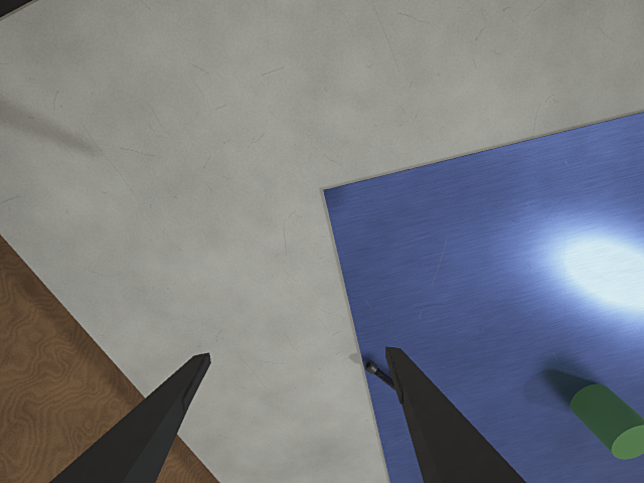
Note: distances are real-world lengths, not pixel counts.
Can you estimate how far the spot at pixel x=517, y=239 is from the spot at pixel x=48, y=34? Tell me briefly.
Just about 10.5 inches.
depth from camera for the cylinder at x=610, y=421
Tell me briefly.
Around 9 inches.
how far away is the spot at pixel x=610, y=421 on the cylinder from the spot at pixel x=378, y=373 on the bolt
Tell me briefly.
Roughly 6.6 inches.
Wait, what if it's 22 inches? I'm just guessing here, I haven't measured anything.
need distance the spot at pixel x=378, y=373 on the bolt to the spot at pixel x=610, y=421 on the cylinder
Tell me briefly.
It comes to 6.6 inches.
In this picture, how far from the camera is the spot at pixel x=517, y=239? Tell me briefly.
Looks like 7.9 inches.
